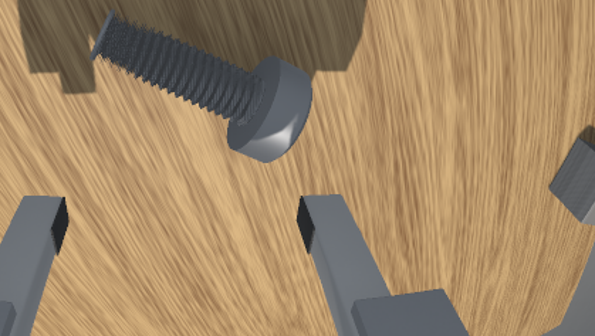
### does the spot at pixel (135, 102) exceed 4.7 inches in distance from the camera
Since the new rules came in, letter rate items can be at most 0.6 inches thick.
yes

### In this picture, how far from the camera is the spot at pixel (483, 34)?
Roughly 7.5 inches.

